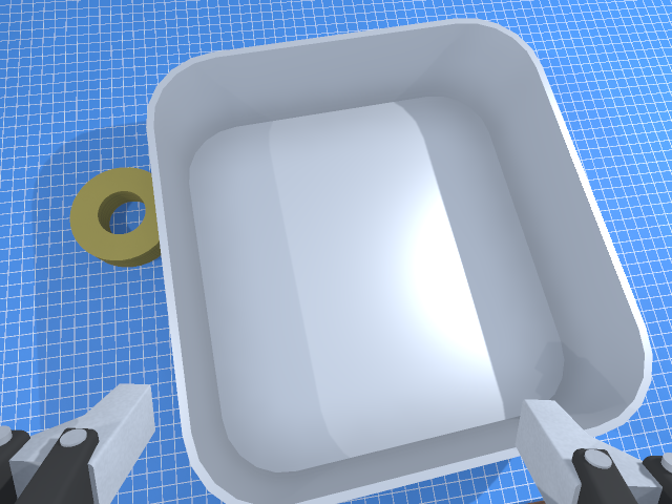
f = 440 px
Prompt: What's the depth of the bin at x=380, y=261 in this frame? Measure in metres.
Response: 0.324 m.

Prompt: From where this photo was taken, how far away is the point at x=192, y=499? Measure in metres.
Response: 0.278 m.

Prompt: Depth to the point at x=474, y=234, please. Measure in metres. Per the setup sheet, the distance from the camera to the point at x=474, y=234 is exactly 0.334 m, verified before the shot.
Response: 0.334 m.

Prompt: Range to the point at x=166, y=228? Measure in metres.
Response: 0.242 m.

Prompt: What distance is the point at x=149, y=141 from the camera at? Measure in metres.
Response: 0.255 m.

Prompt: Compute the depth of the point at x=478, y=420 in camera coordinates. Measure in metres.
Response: 0.298 m.

